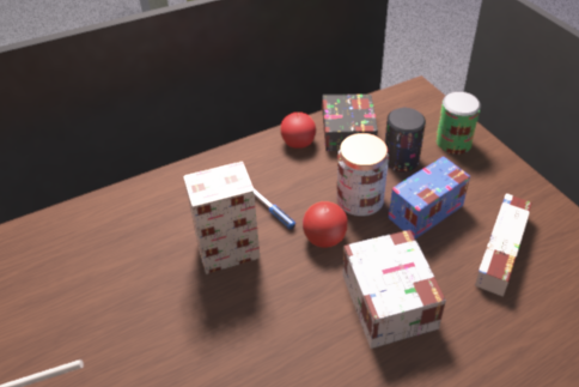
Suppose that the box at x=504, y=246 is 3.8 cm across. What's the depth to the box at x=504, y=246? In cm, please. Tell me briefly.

The camera is 81.8 cm from the box at x=504, y=246.

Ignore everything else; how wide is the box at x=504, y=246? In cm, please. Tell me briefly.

According to the information above, 3.8 cm.

